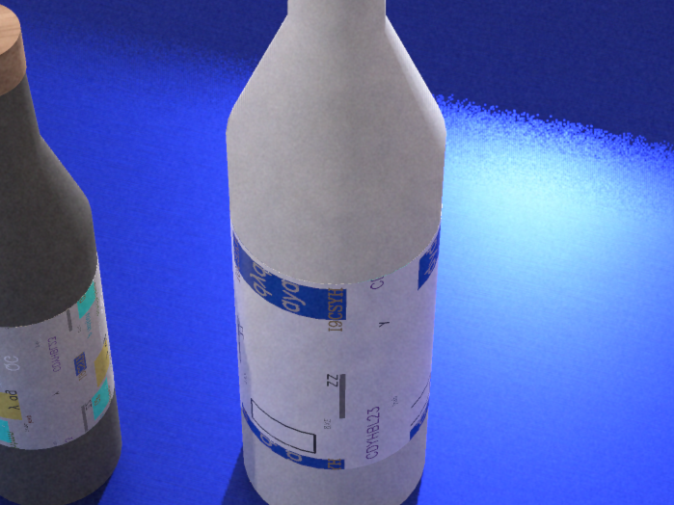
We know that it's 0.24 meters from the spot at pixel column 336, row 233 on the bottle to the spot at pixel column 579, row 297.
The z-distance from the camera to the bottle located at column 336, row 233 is 0.644 meters.
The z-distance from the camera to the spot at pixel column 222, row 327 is 0.845 meters.
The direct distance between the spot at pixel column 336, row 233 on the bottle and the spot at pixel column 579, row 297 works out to 0.24 meters.
